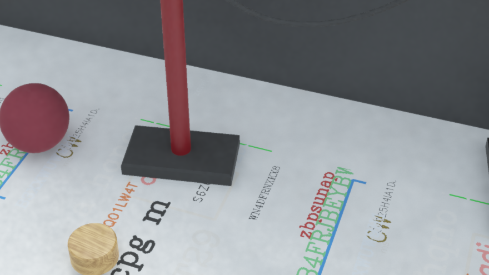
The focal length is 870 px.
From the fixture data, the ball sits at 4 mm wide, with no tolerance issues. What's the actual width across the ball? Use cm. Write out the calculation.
4 mm can't be right, so I'll go by the picture.
Depth ~ 80.9 cm
Edge pixels: (2, 102), (65, 133)
Apparent size = sqrt((65 - 2)**2 + (133 - 102)**2) = 70 px
Actual size = depth * apparent size / focal length = 80.9 * 70 / 870 = 6.5 cm
